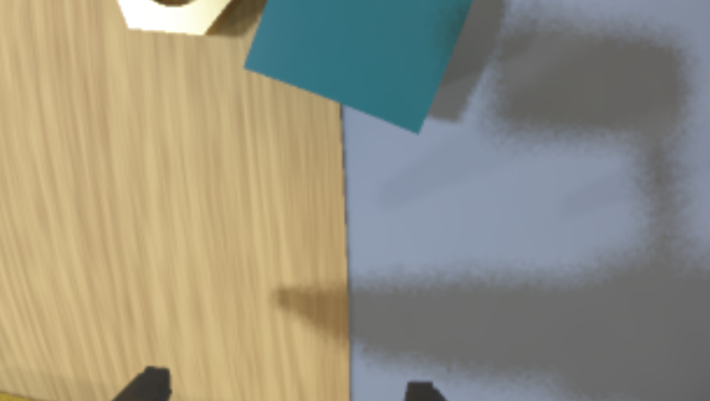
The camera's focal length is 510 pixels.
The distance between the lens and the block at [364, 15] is 116 mm.
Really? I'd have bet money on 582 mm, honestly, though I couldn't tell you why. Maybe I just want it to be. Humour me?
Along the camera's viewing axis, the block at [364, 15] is 116 mm out.
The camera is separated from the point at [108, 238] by 172 mm.
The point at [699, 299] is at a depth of 214 mm.
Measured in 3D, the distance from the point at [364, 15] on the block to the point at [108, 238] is 122 mm.
